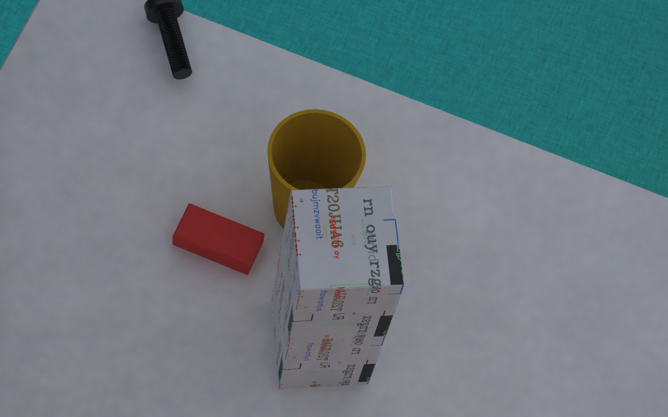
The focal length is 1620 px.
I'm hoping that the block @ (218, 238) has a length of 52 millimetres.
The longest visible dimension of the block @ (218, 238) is 63 millimetres.
